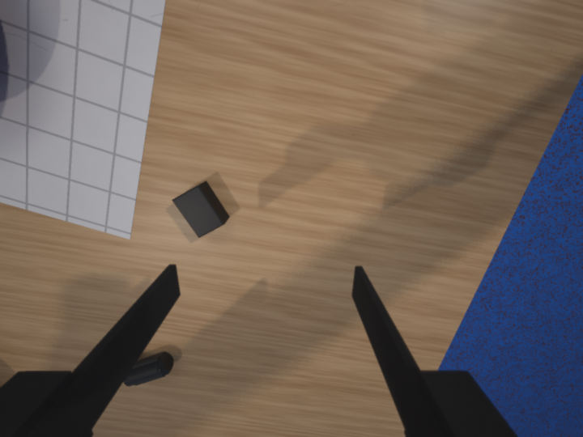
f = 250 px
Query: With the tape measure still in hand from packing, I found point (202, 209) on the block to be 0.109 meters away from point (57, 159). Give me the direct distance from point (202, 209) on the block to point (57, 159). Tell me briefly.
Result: It comes to 0.109 meters.
